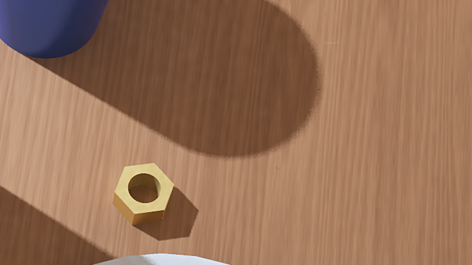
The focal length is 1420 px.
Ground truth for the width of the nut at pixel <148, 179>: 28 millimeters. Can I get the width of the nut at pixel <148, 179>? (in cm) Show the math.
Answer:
Actual size = 2.8 cm, as given
So the width is 2.8 cm.
